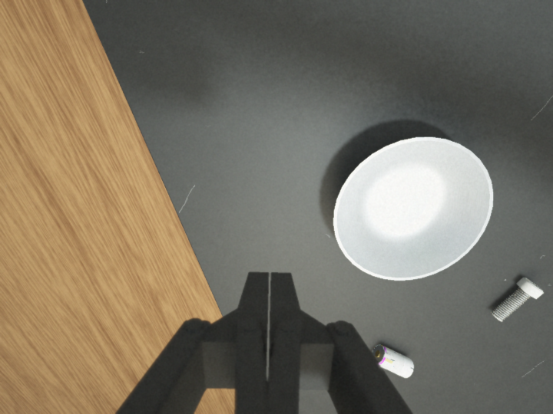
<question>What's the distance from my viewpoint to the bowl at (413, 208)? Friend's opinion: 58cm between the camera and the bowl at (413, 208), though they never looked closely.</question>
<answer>35.6cm</answer>
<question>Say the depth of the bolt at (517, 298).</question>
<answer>39.1cm</answer>
